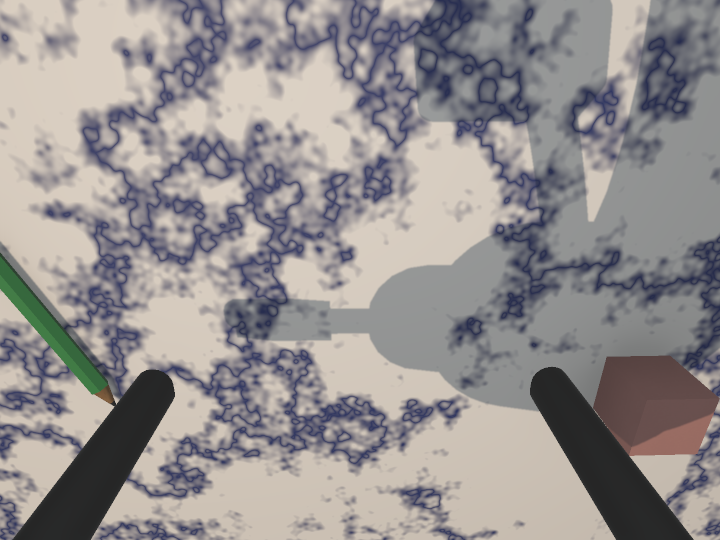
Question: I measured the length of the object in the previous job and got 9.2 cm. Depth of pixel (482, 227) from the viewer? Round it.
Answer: about 16 cm

